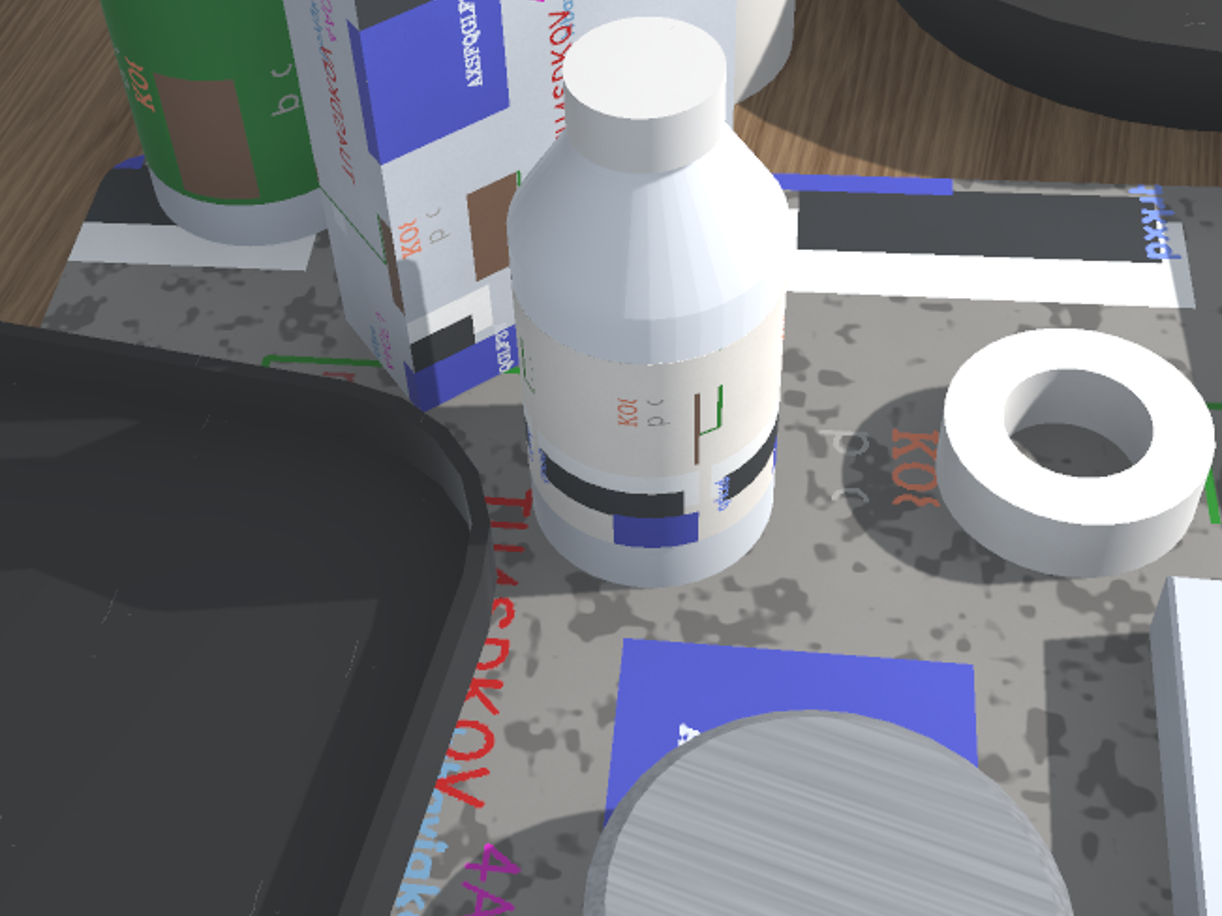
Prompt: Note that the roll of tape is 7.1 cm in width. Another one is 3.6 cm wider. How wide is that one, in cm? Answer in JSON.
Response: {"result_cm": 10.7}

